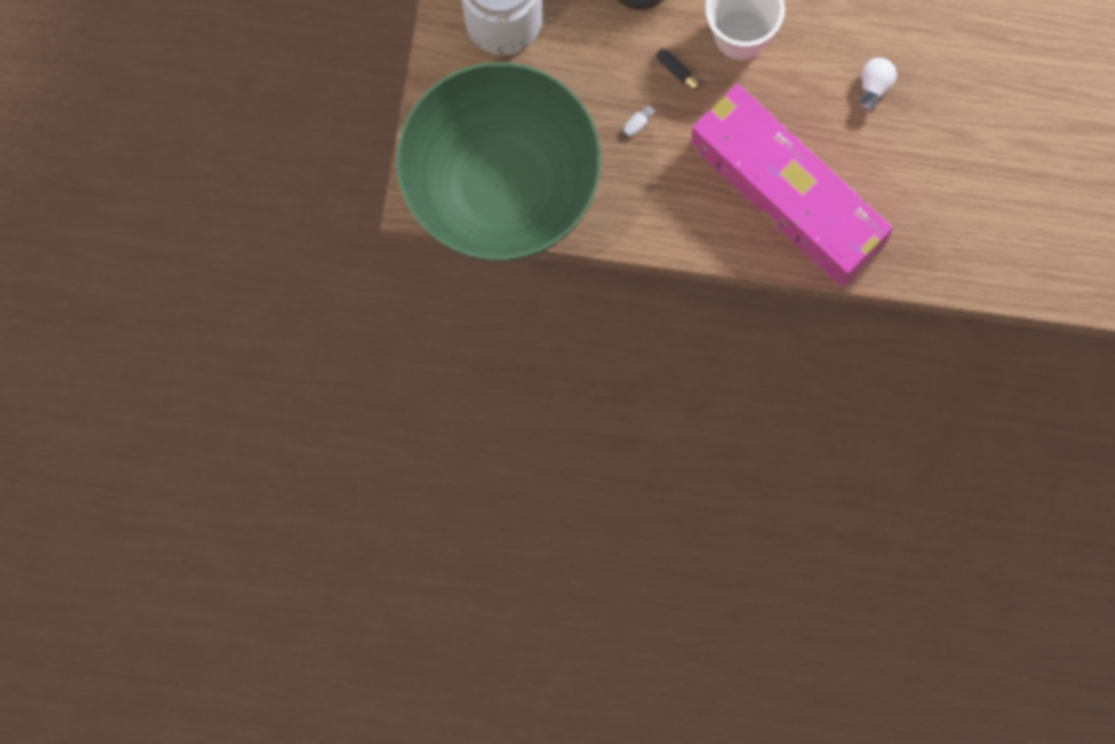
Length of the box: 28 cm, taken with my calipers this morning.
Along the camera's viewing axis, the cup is 386 cm out.
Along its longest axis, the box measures 28 cm.
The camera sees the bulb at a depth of 381 cm.
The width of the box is 10 cm.
